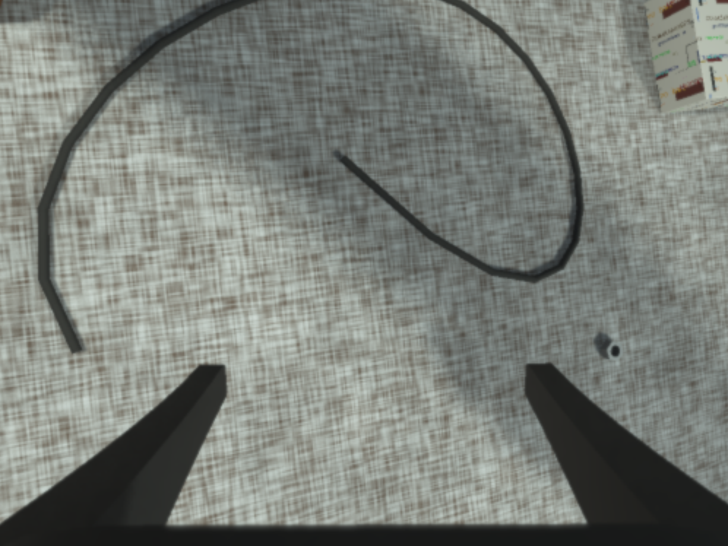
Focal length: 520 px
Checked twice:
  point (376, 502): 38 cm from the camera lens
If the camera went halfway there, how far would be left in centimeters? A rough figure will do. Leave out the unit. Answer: 19
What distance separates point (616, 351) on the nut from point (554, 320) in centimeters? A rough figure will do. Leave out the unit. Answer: 6
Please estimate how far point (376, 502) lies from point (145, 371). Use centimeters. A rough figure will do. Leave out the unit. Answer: 18
